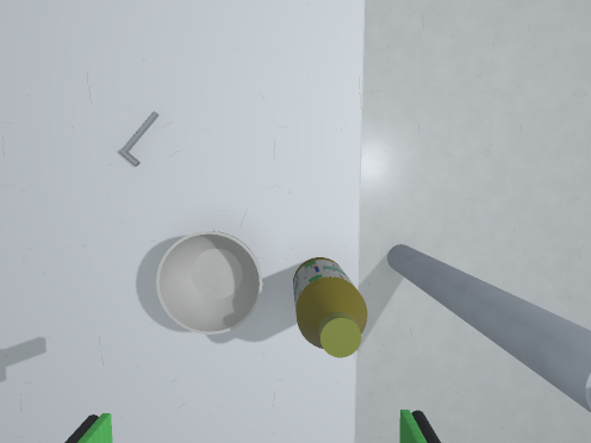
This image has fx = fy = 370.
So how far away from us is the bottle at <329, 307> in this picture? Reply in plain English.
Depth: 0.286 m.

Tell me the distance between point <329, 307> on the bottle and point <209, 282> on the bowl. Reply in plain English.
About 0.174 m apart.

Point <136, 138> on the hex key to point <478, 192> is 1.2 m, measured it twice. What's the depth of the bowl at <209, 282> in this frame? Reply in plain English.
0.436 m from the camera.

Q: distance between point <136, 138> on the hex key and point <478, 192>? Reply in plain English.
1.2 m

